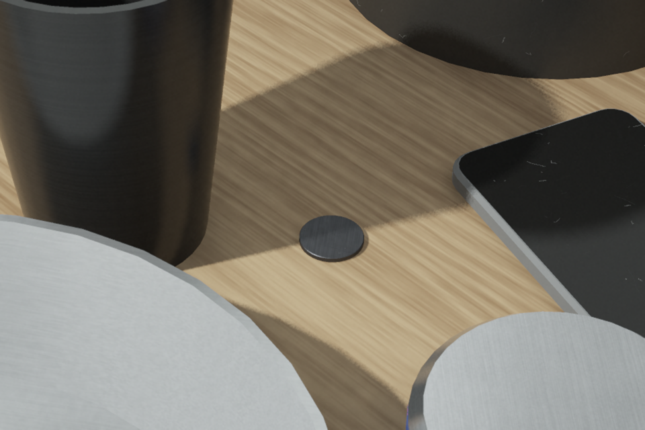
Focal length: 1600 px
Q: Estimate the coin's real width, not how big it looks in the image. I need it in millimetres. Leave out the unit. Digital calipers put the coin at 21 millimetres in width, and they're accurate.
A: 21
